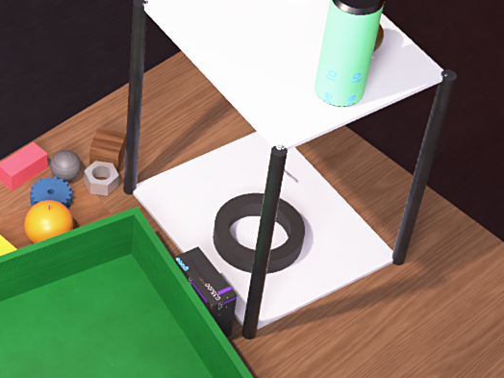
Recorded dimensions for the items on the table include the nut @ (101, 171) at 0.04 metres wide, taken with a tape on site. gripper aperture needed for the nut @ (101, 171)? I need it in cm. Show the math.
Physical span = 4.0 cm, as given
No estimate is needed, so the answer is 4.0 cm.
